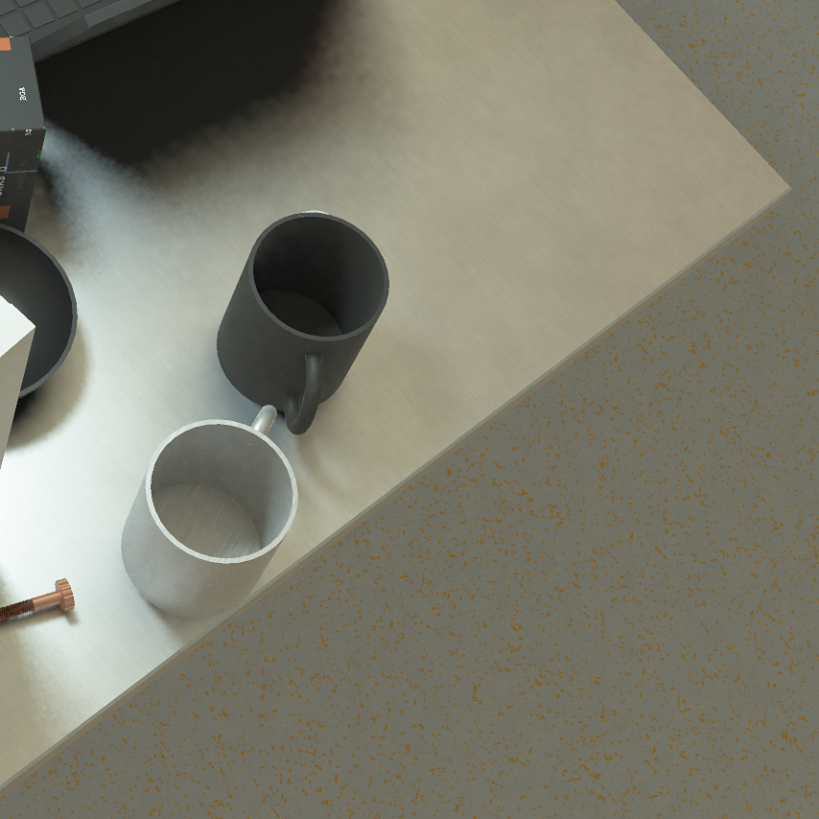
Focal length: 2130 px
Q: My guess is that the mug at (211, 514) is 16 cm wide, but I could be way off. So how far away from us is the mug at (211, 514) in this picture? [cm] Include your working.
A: Real size ≈ 9.4 cm
Endpoints: (144, 477), (285, 536)
Size in pixels = √((285 − 144)² + (536 − 477)²) = 153 px
Distance from the camera = focal length × real size ÷ size in pixels = 2130 × 9.4 ÷ 153 = 130.9 cm
